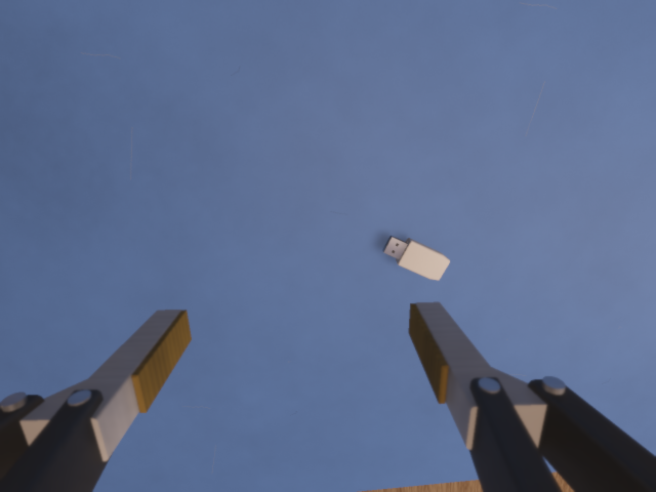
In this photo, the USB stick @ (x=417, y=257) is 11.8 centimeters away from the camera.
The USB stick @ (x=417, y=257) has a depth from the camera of 11.8 centimeters.
